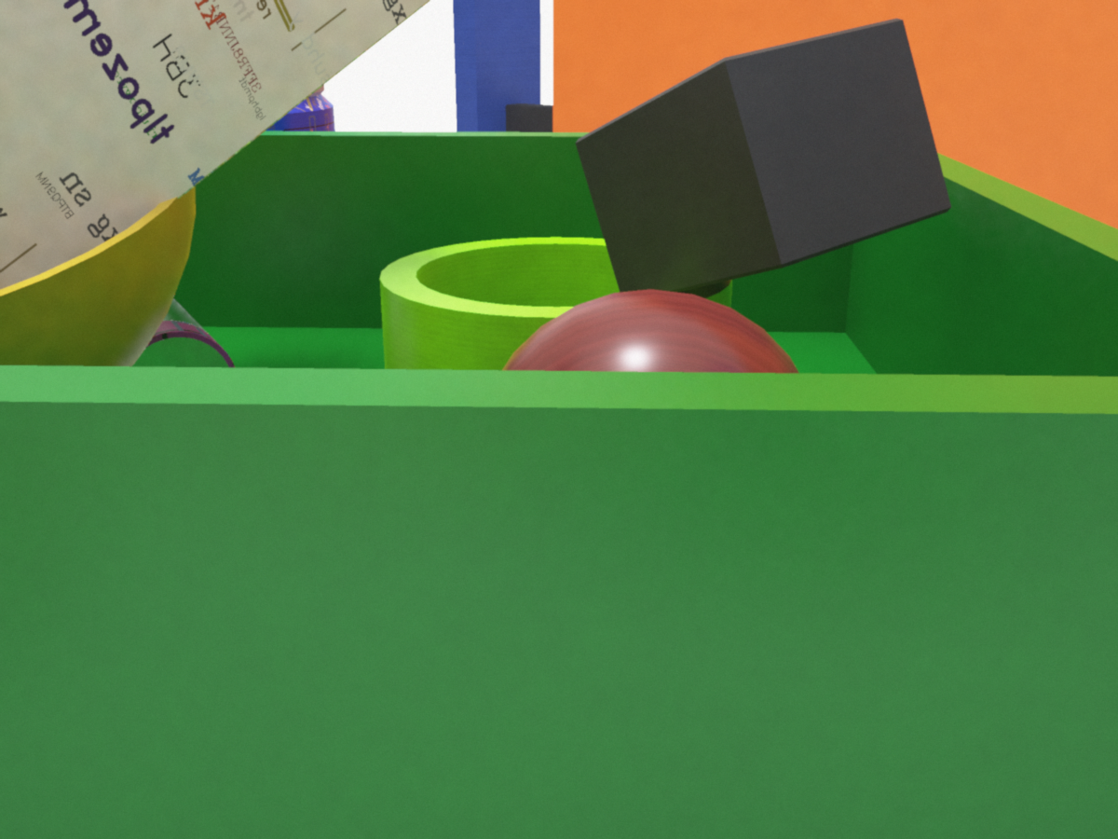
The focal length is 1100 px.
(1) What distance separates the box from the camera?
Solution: 22.1 cm.
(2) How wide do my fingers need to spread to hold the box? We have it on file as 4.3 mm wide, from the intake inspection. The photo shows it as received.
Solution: I think there's been a mix-up: it looks like 4.3 cm, not 4.3 mm.
